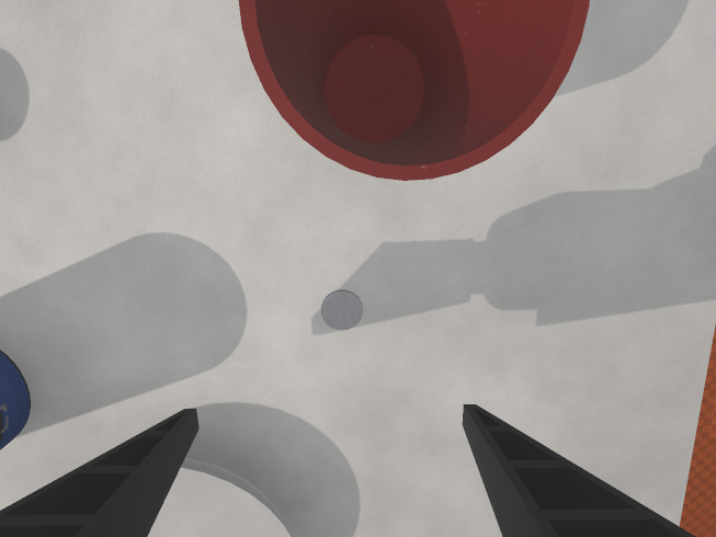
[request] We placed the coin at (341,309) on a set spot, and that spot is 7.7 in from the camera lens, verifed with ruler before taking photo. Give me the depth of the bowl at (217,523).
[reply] 8.8 in
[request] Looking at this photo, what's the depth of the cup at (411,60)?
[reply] 6.5 in
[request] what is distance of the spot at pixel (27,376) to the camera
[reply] 7.8 in
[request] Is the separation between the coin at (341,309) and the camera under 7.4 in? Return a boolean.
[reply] false
